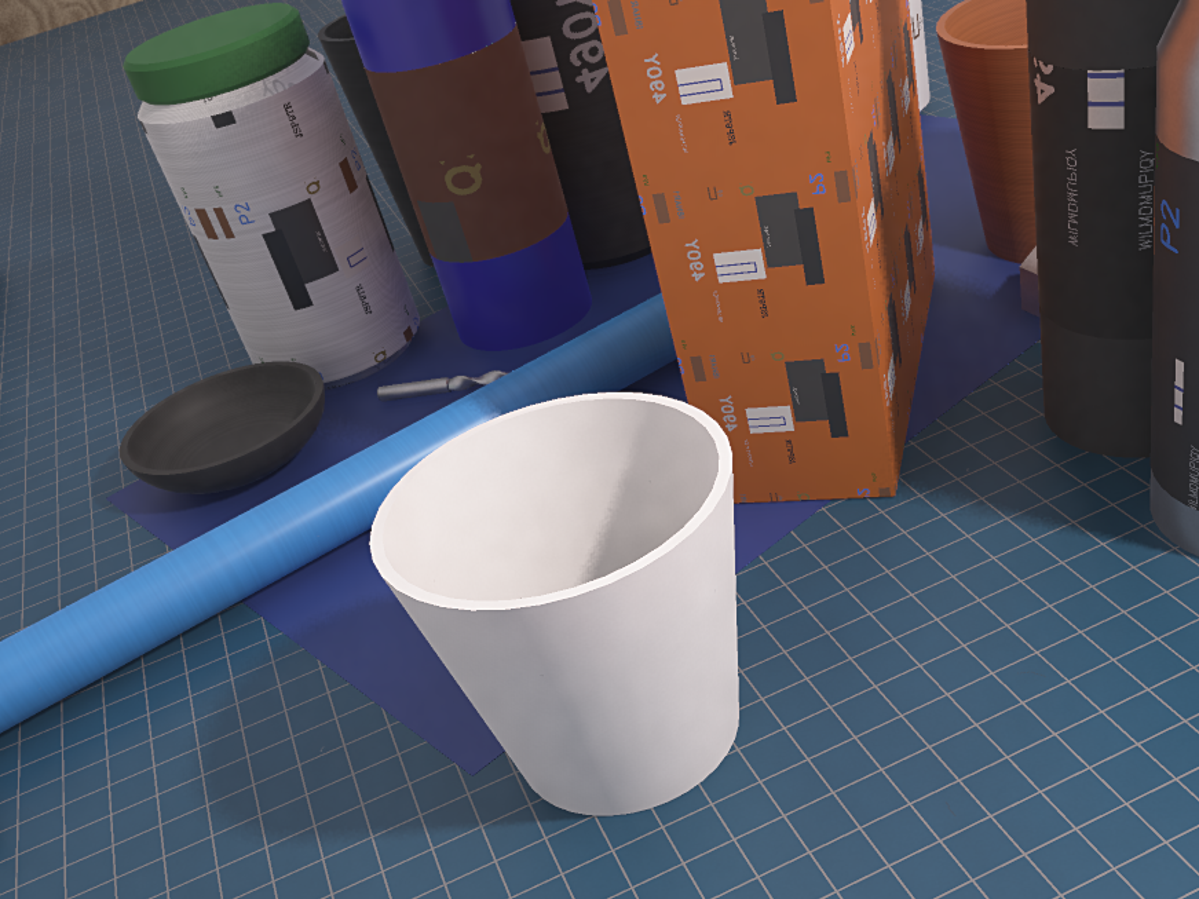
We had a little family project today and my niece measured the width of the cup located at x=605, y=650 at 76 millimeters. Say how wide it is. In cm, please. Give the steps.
True size: about 7.6 cm, as given
So the width is 7.6 cm.
